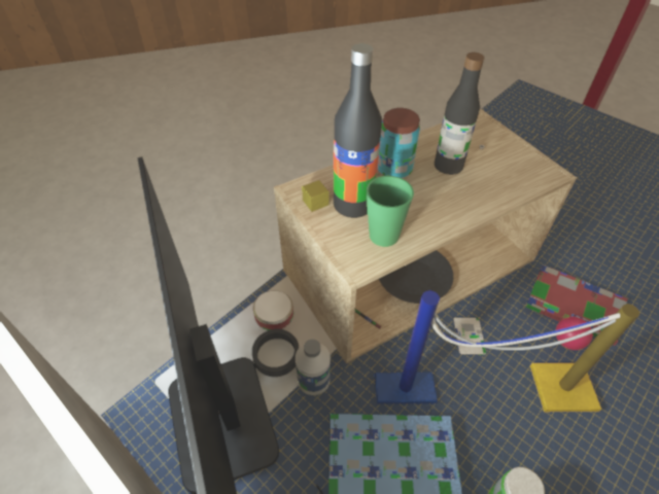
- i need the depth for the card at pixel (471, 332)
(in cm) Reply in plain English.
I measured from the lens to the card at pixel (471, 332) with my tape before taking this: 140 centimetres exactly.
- The stated value is 140 centimeters.
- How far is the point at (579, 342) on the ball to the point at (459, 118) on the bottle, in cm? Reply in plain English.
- It comes to 68.8 centimeters.
